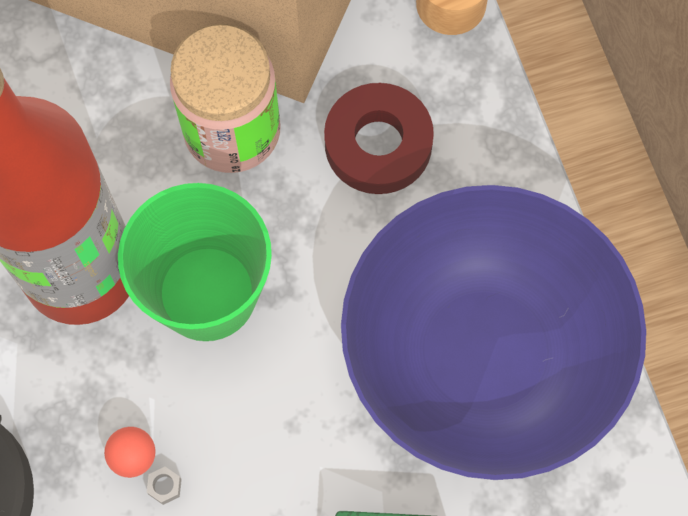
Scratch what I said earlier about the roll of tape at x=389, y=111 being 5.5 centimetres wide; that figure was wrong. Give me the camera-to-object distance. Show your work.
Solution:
True size ~ 7.1 cm
Opposite edges: (324, 138), (433, 138)
Apparent size = 433 - 324 = 109 px
Focal length ~ 1470 px
Distance from the camera = focal length * true size / apparent size = 1470 * 7.1 / 109 = 95.8 cm
